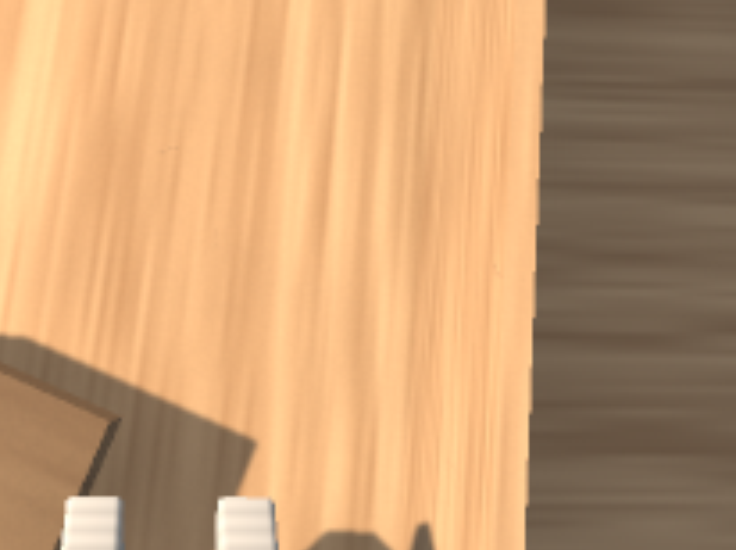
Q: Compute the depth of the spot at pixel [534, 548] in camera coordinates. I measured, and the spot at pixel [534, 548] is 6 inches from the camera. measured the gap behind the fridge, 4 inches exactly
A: It's 6 inches away.
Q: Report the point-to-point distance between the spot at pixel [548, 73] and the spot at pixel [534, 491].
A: I get 2 inches.
